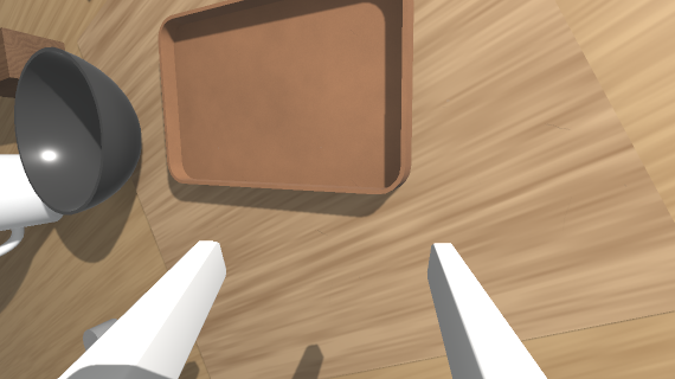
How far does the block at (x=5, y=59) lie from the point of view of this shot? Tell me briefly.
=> Looks like 298 millimetres.
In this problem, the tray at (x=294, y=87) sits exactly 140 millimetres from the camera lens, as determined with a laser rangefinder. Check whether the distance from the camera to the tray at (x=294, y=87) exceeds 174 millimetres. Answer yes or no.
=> no
